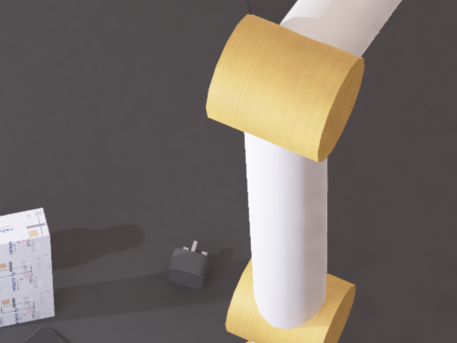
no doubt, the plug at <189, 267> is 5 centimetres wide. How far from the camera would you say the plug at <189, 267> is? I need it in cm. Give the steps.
Real size = 5.0 cm (as stated)
Opposite edges: (172, 258), (207, 269)
Size in the image = √((207 - 172)² + (269 - 258)²) = 37 px
Focal length ≈ 2430 px
Depth = focal length · real size / size in the image = 2430 · 5.0 / 37 = 328.4 cm
